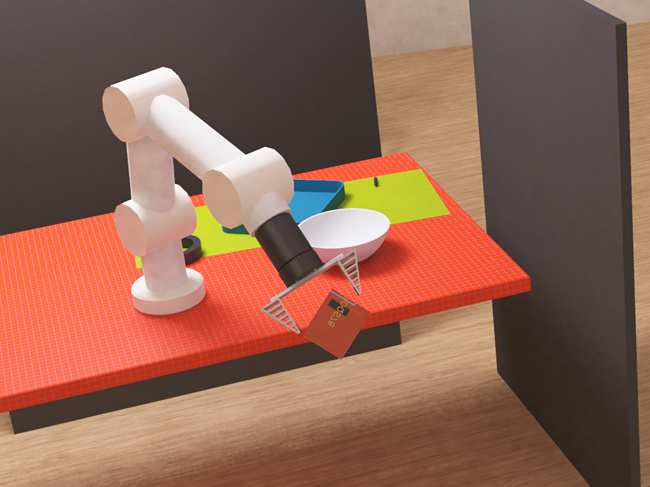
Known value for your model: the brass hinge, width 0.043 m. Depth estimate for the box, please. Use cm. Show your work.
True span ≈ 7.1 cm
Opposite edges: (317, 311), (356, 336)
Span in the image = sqrt((356 - 317)^2 + (336 - 311)^2) = 46 px
Focal length ≈ 1440 px
Distance = focal length * true span / span in the image = 1440 * 7.1 / 46 = 222.3 cm
